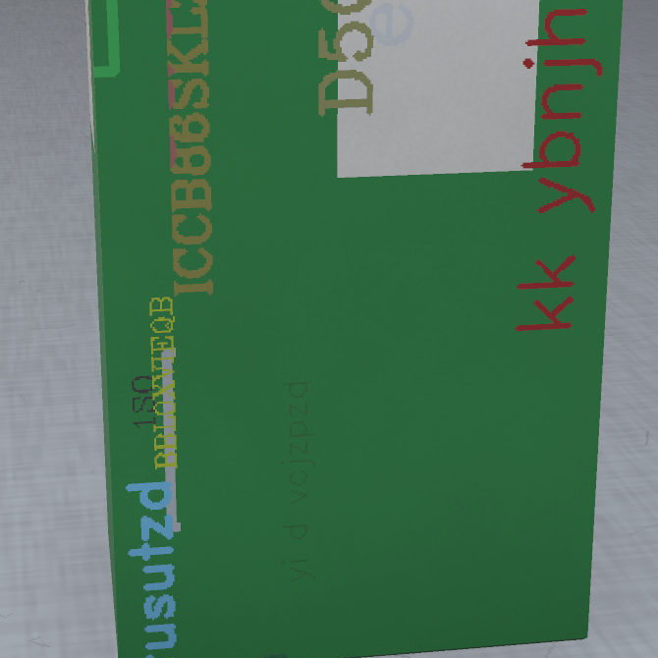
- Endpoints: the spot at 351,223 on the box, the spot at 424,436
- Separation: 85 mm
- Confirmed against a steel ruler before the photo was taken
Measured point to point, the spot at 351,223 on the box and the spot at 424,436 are 85 mm apart.
